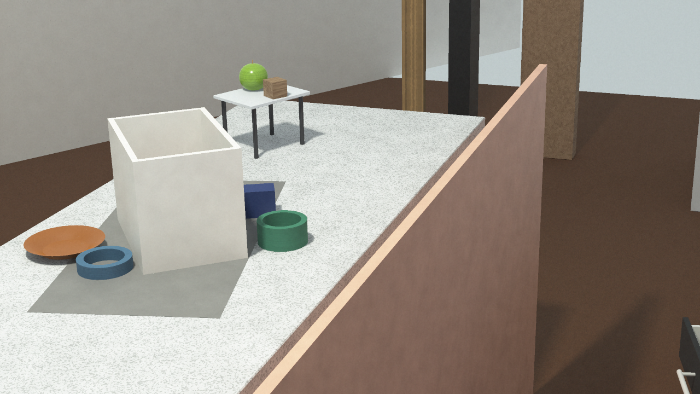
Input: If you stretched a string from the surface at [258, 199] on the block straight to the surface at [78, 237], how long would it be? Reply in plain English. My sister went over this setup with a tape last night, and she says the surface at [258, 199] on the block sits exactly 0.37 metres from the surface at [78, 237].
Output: I get 0.37 metres.
